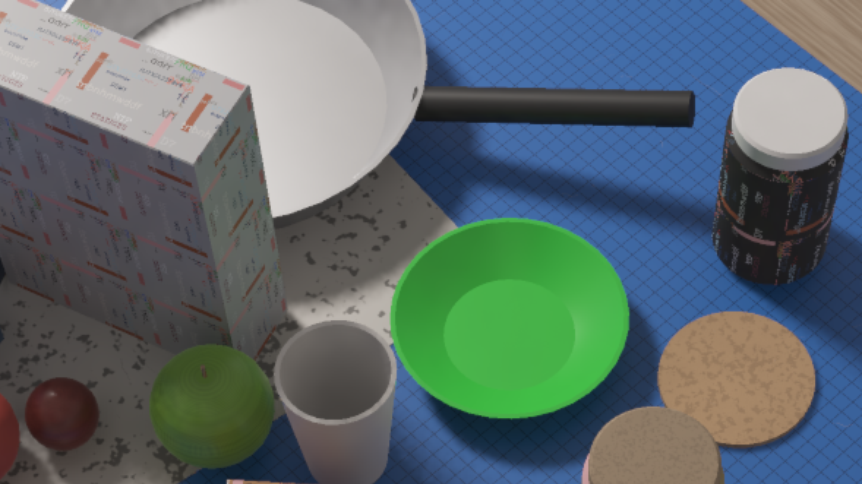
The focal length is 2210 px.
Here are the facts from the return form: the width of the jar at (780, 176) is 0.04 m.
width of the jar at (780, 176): 0.04 m
